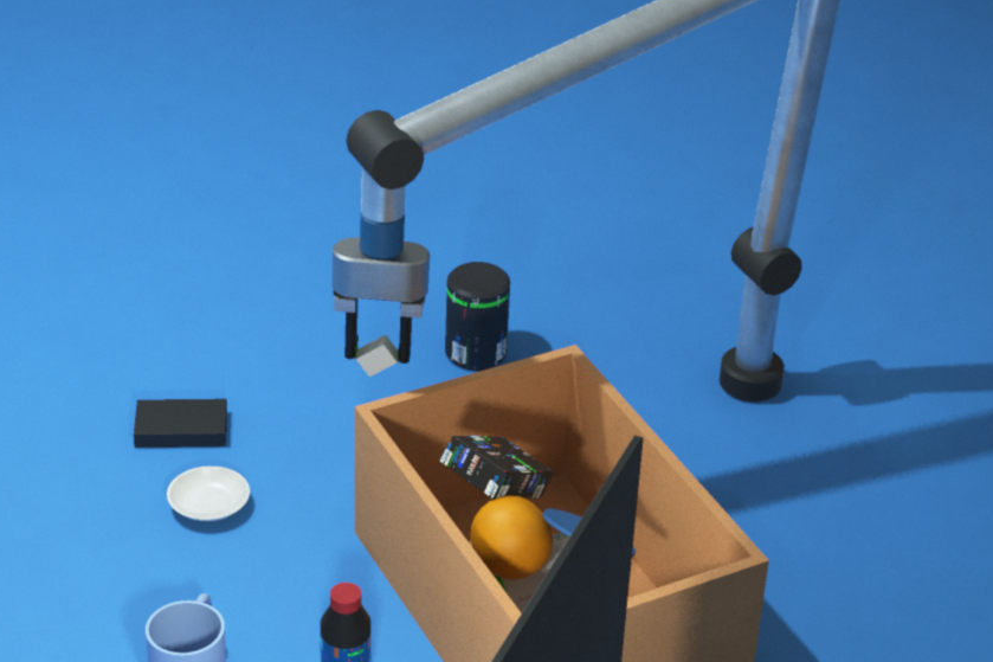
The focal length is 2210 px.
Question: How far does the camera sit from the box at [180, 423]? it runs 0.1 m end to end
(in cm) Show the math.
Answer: True span ≈ 10.0 cm (your figure)
Endpoints: (135, 423), (226, 423)
Span in pixels = 226 − 135 = 91 px
Distance from the camera = focal length × true span ÷ span in pixels = 2210 × 10.0 ÷ 91 = 242.9 cm
